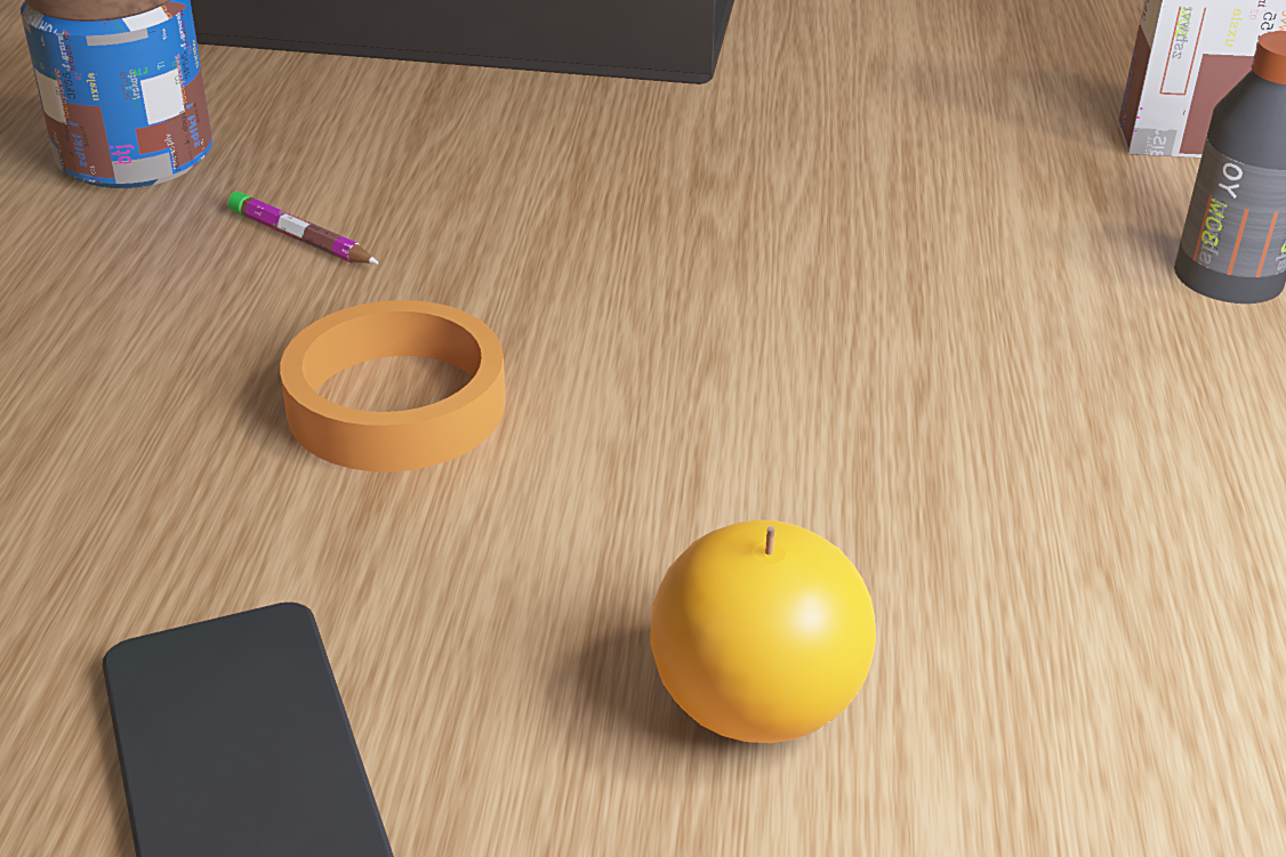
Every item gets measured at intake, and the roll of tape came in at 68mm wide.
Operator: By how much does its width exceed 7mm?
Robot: 61mm
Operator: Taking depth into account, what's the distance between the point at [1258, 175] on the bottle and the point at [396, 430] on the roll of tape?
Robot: approximately 305mm
